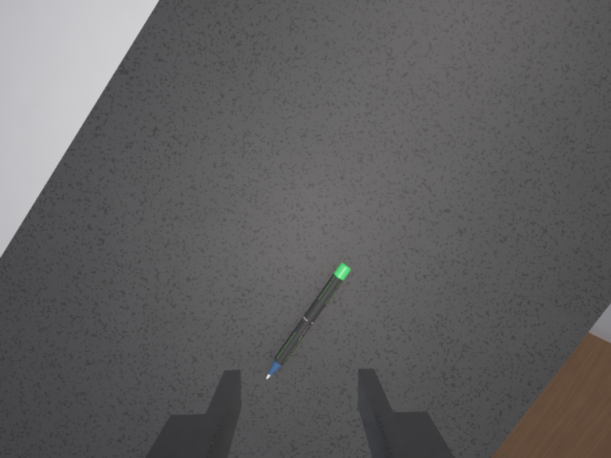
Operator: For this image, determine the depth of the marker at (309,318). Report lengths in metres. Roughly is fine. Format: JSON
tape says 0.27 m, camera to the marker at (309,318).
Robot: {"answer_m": 0.27}
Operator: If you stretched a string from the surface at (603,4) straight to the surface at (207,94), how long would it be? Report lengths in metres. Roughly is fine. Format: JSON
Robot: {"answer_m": 0.29}
